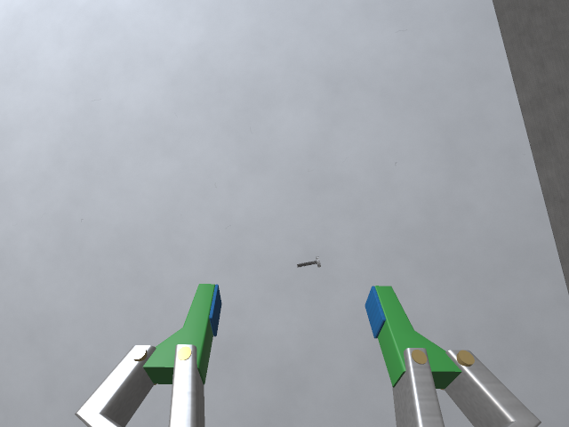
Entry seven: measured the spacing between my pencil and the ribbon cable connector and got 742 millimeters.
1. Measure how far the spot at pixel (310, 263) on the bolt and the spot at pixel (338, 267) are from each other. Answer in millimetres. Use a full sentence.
Going straight from the spot at pixel (310, 263) on the bolt to the spot at pixel (338, 267) covers 26 millimeters.
